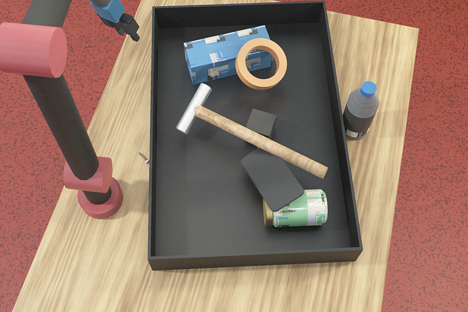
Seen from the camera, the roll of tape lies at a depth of 50.2 inches.
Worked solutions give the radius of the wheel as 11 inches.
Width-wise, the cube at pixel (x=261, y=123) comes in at 2.2 inches.
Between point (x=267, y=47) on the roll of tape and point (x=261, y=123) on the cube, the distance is 6.9 inches.
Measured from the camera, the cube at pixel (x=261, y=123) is 48.3 inches away.
